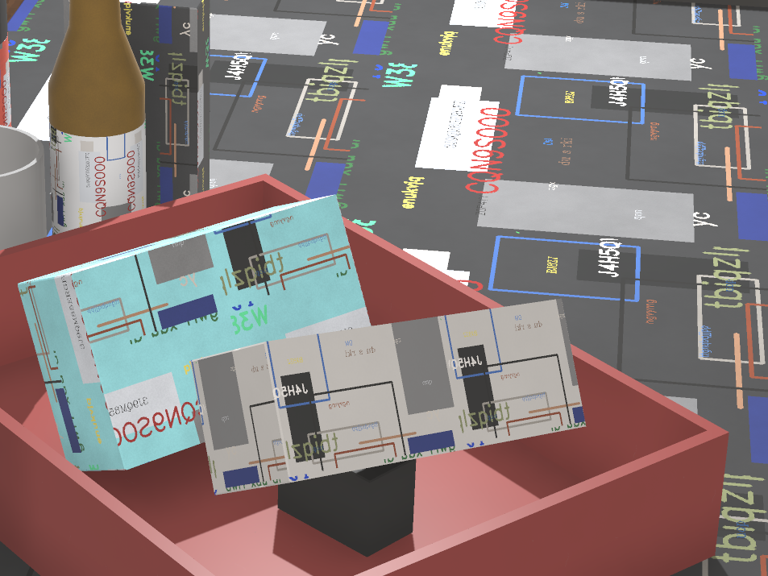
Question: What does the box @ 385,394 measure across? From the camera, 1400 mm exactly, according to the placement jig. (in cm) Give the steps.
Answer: Distance from the camera = 140.0 cm (given)
Endpoints: (375, 325), (400, 461)
Size in pixels = sqrt((400 - 375)**2 + (461 - 325)**2) = 138 px
Focal length ~ 2390 px
Real size = distance from the camera * size in pixels / focal length = 140.0 * 138 / 2390 = 8.1 cm
